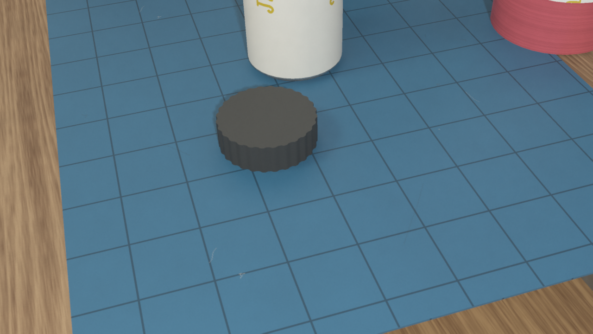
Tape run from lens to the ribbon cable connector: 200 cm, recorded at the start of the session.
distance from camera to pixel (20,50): 52 cm.
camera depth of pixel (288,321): 33 cm.
